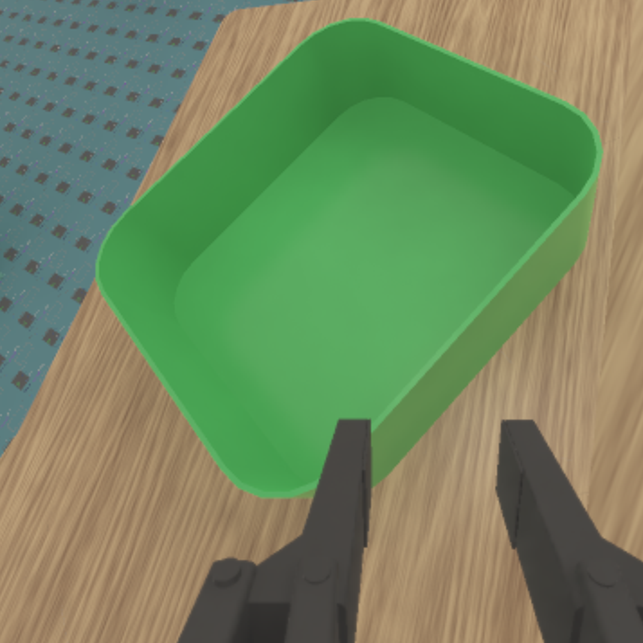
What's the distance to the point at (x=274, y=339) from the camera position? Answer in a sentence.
It's 28.9 centimeters away.
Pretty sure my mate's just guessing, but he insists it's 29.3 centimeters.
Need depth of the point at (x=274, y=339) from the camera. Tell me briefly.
About 28.9 centimeters from the camera.
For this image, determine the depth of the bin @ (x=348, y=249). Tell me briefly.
28.9 centimeters from the camera.
